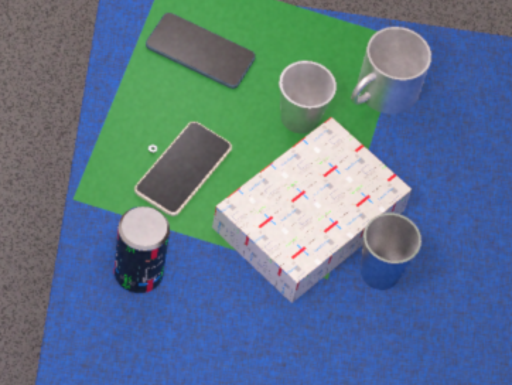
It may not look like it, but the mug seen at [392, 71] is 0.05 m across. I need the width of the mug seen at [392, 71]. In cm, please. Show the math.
Actual span = 5.0 cm (given)
There's nothing to calculate: the width is 5.0 cm.
